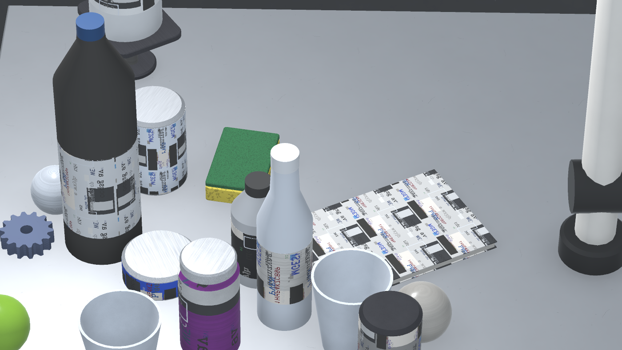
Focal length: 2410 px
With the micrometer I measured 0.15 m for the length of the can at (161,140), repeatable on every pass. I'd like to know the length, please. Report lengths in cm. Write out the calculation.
Real span: about 15.0 cm (from the question)
So the length is 15.0 cm.
